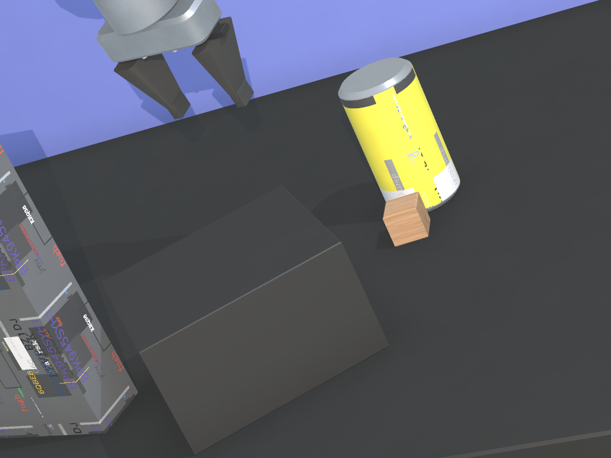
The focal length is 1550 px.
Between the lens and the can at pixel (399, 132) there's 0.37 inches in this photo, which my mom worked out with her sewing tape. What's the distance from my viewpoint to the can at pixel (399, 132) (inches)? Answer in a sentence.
That 0.37 inches doesn't fit this picture. I'd estimate 50.3 inches.

